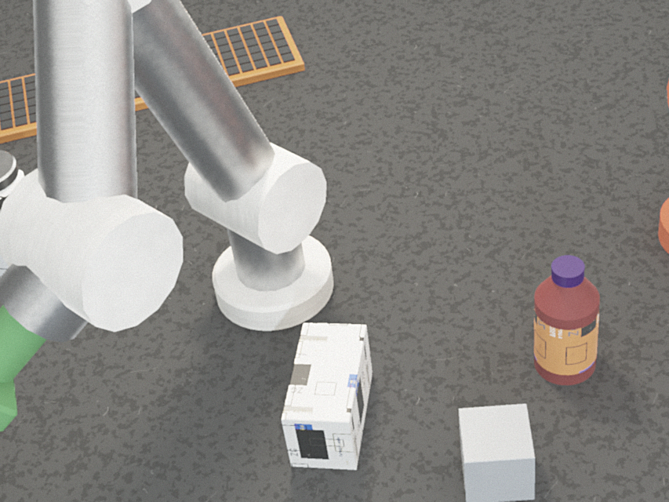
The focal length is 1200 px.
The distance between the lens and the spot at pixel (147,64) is 0.994 meters.
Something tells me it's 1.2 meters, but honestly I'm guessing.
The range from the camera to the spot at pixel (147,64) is 0.994 meters.
